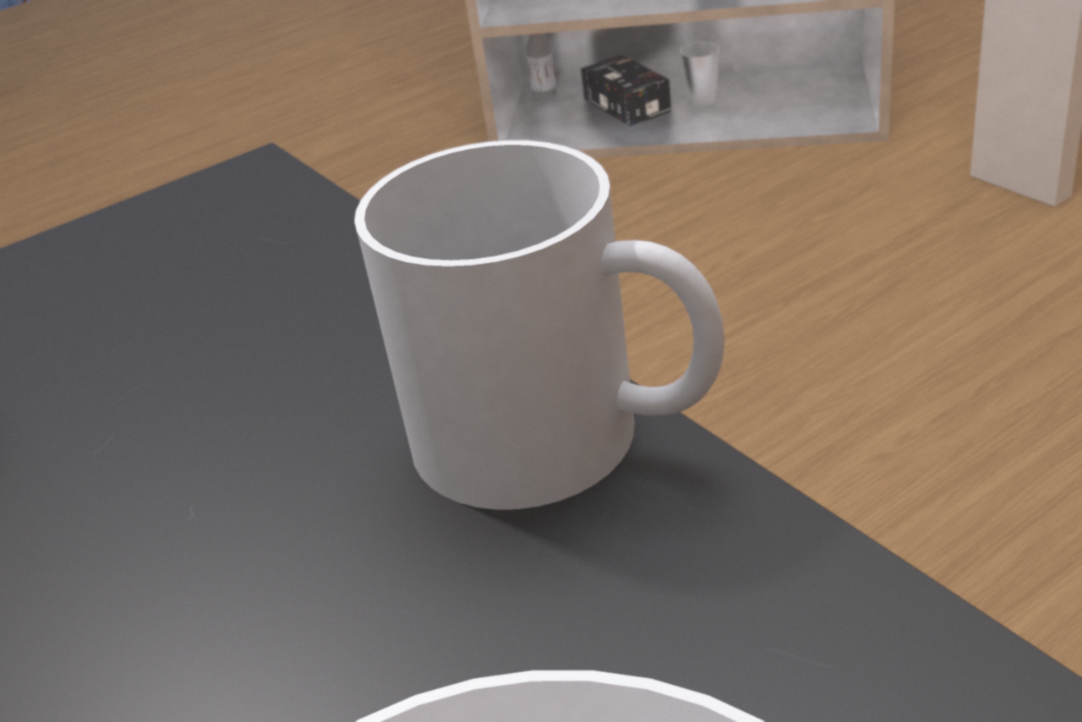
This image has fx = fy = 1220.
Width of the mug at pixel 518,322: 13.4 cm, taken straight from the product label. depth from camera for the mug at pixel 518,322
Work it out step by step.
Actual span = 13.4 cm (as stated)
Endpoints: (387, 353), (703, 276)
Span in pixels = sqrt((703 - 387)^2 + (353 - 276)^2) = 325 px
Distance from the camera = focal length * actual span / span in pixels = 1220 * 13.4 / 325 = 50.3 cm
